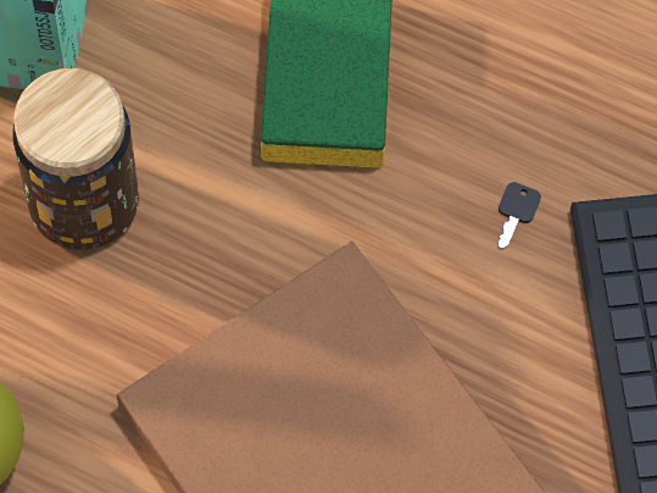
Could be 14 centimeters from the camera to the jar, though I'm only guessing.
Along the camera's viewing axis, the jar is 125 centimeters out.
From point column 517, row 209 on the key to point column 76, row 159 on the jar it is 26 centimeters.
